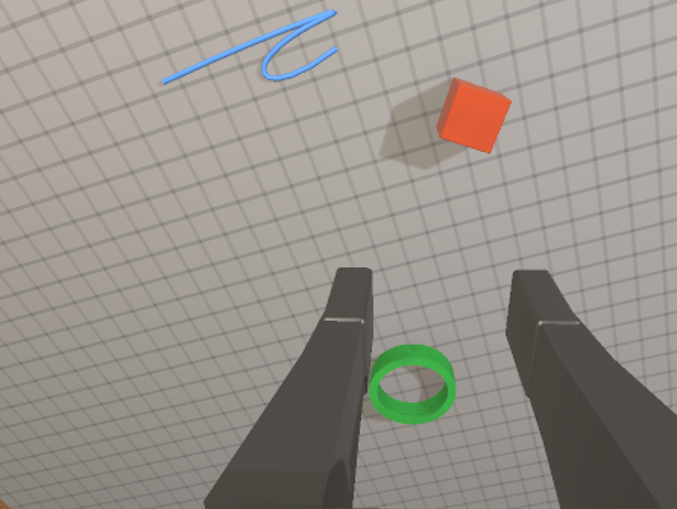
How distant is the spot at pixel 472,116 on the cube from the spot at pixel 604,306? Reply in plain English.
Close to 254 mm.
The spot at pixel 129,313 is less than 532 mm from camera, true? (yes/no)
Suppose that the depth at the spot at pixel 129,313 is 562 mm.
No.
